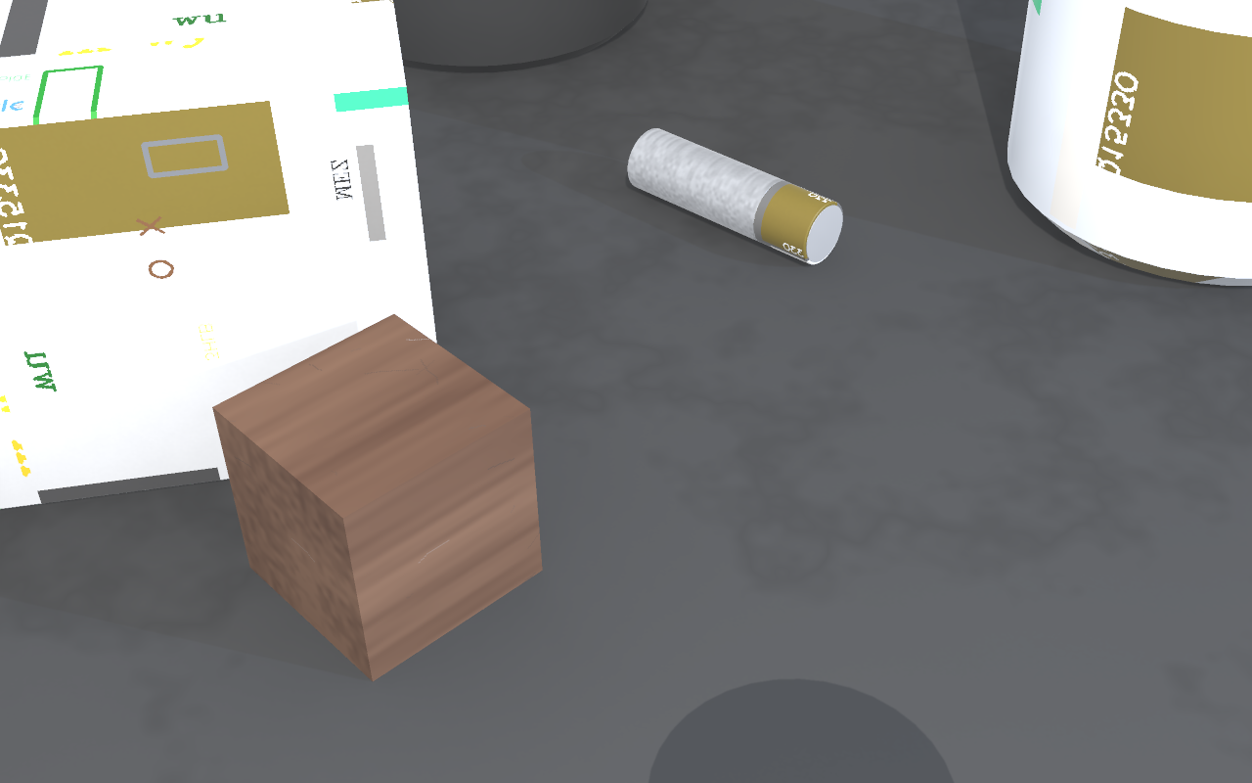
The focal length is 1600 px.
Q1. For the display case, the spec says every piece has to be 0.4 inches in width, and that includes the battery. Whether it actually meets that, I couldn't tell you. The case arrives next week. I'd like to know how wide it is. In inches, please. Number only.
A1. 0.5

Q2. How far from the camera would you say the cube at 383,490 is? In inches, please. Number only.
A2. 9.4

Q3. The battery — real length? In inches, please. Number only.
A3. 2

